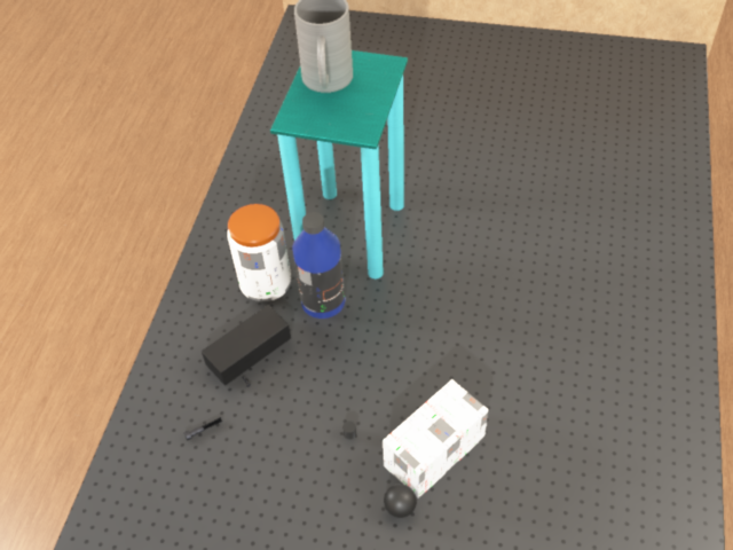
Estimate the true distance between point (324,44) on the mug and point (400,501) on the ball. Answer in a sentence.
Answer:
That's roughly 59.5 centimetres.
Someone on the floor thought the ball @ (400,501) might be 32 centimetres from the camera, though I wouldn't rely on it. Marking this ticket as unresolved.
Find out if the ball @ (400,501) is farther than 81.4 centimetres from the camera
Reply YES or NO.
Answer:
YES
